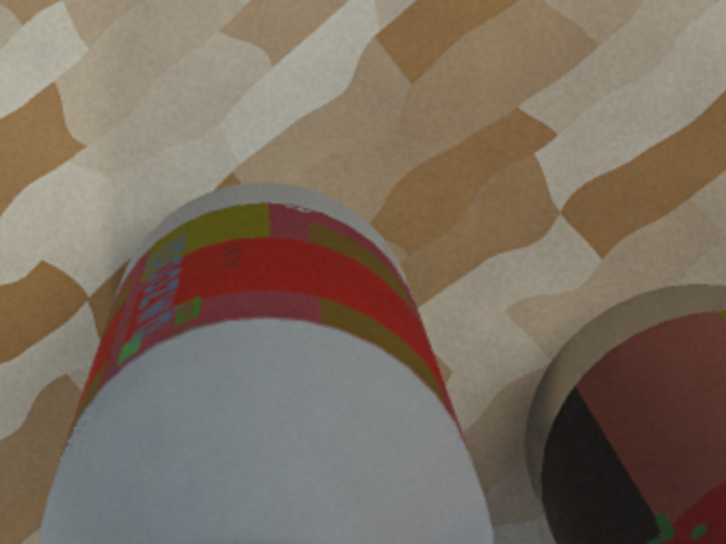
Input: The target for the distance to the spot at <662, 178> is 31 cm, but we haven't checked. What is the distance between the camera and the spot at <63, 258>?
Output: 23 cm
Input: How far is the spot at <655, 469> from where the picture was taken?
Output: 18.8 cm
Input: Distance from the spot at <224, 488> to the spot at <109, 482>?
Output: 1.5 cm
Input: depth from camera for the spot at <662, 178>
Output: 23.3 cm
